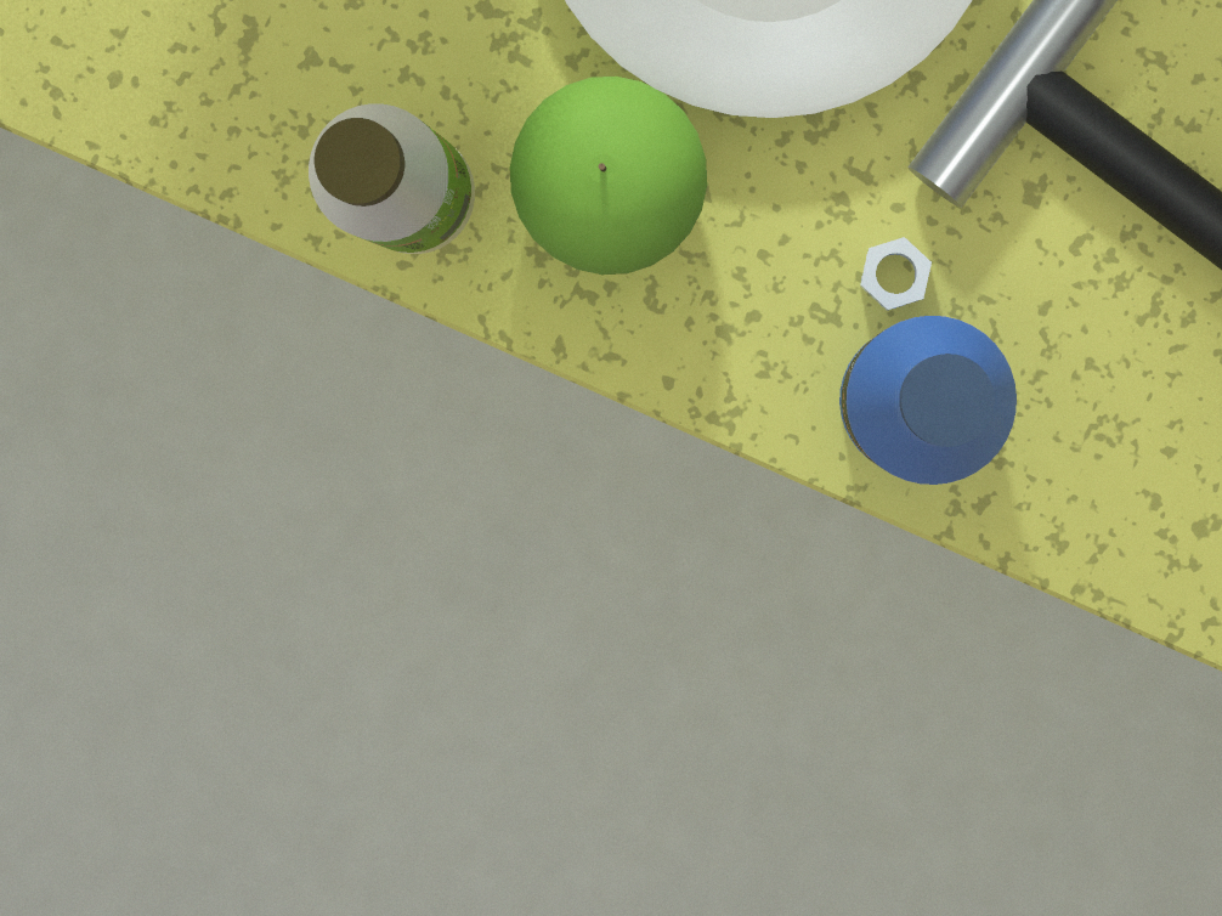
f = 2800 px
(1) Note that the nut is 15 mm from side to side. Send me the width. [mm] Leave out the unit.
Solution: 15
